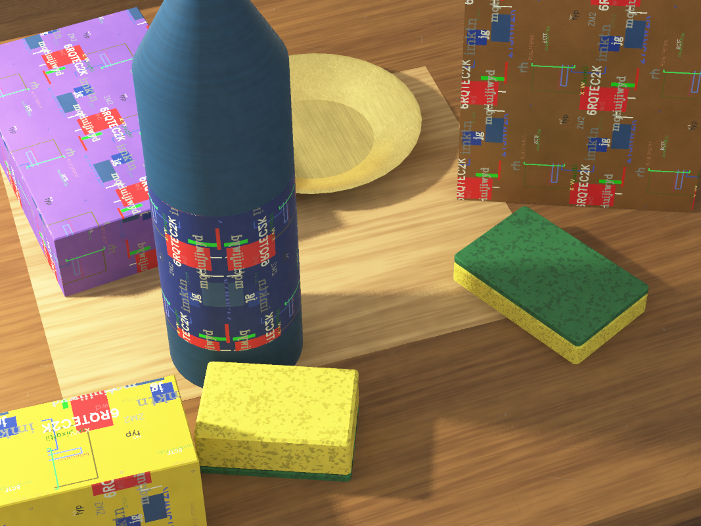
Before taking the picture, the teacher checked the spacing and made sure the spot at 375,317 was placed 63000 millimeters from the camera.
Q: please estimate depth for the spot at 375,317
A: Roughly 1104 millimeters. The 63000 millimeters figure must have the wrong number or unit.
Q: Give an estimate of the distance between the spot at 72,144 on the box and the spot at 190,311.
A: 201 millimeters
